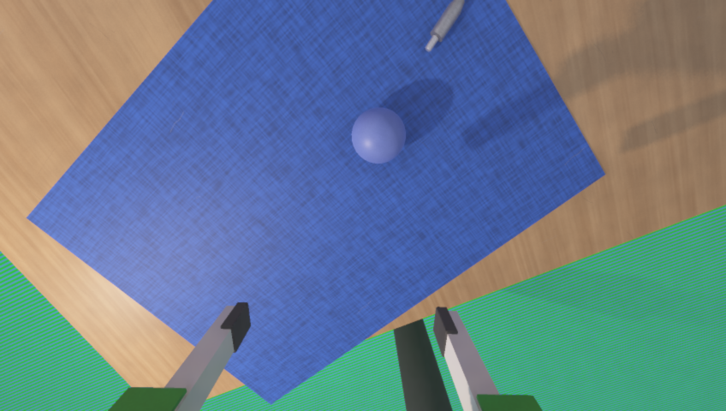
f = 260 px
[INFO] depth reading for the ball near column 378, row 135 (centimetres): 18.2
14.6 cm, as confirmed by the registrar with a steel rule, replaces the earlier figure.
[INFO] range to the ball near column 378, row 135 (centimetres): 14.6
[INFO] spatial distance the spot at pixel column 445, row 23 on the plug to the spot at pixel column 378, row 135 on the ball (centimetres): 8
